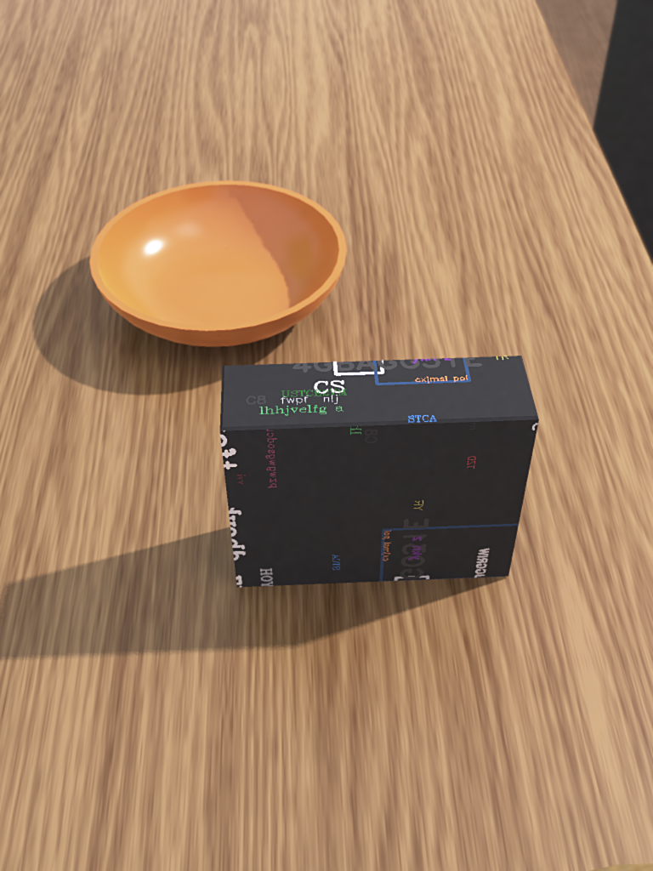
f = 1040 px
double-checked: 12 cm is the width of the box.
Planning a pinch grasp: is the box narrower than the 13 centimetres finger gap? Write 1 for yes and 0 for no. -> 1
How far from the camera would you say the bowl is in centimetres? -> 62.2 centimetres.
